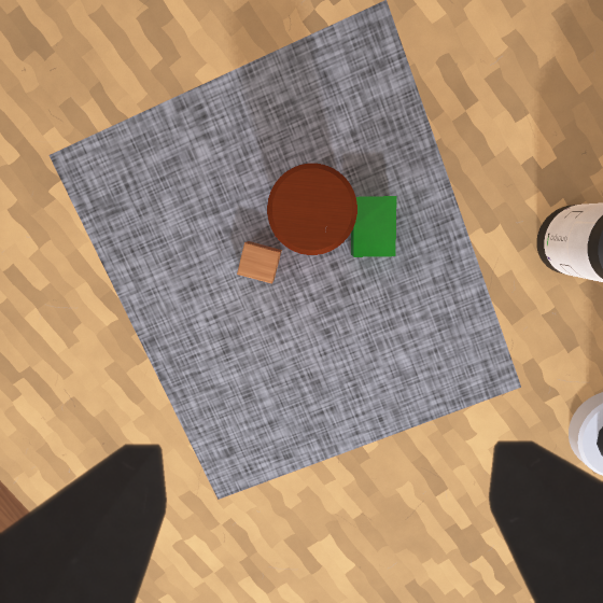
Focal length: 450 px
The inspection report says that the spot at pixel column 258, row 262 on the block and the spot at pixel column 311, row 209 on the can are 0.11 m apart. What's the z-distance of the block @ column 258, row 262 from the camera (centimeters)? About 40.2 centimeters.
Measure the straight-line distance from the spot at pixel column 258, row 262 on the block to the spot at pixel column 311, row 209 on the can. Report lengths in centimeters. 11 centimeters.
